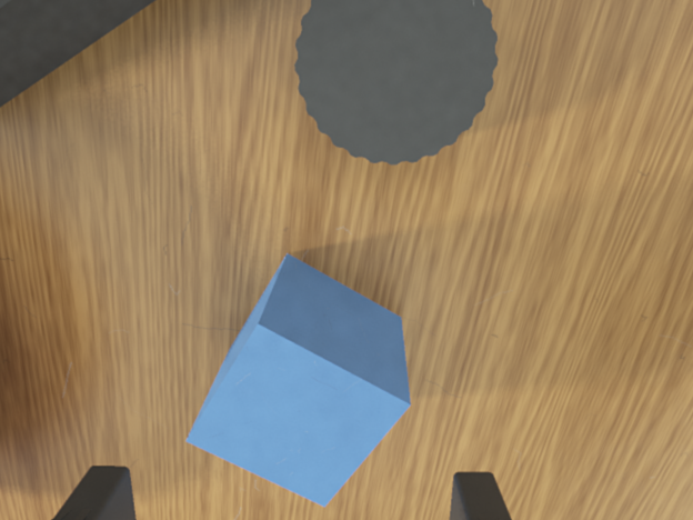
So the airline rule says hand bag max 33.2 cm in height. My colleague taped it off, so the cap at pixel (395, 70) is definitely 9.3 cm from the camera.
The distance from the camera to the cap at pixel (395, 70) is 9.3 cm.
